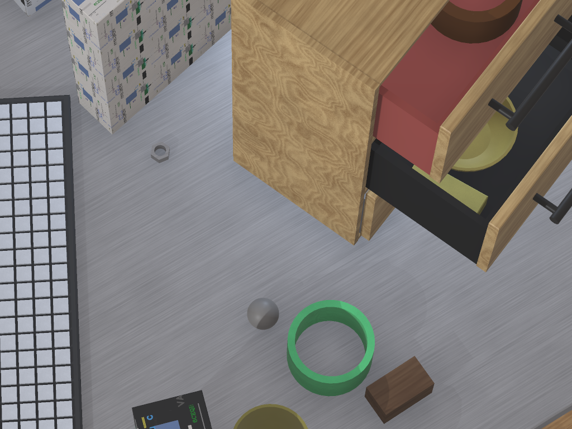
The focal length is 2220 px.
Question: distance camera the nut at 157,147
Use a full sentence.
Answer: The depth of the nut at 157,147 is 2.43 metres.

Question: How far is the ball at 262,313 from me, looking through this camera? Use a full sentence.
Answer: The range from the camera to the ball at 262,313 is 2.34 metres.

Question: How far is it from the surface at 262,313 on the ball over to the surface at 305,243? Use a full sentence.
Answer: The Euclidean distance from the surface at 262,313 on the ball to the surface at 305,243 measures 0.11 metres.

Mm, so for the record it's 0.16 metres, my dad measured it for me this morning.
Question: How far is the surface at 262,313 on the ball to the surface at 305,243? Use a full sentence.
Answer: The segment joining the surface at 262,313 on the ball and the surface at 305,243 has a length of 0.16 metres.

